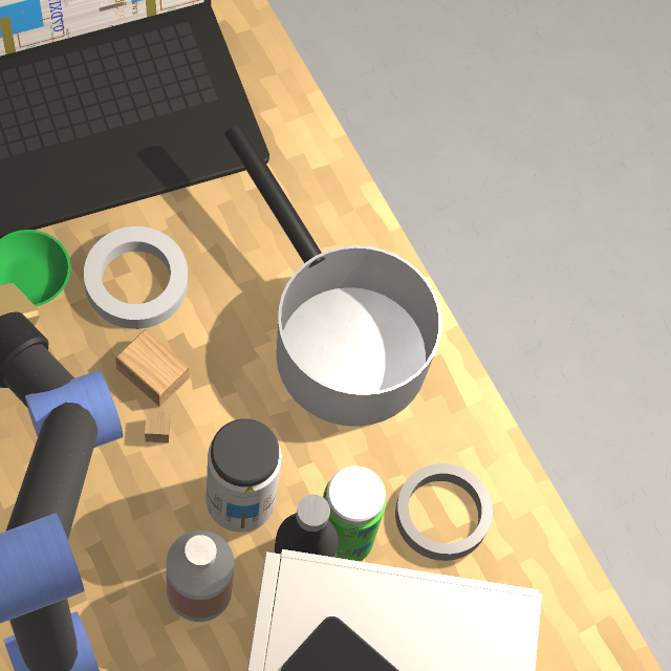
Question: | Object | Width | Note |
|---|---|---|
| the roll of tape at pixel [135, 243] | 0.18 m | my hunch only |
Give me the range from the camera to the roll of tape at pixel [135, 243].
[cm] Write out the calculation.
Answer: True size: about 11.1 cm
Edges: (84, 277), (187, 277)
Size in pixels = 187 - 84 = 103 px
Focal length: about 1790 px
Distance = focal length * true size / size in pixels = 1790 * 11.1 / 103 = 192.9 cm
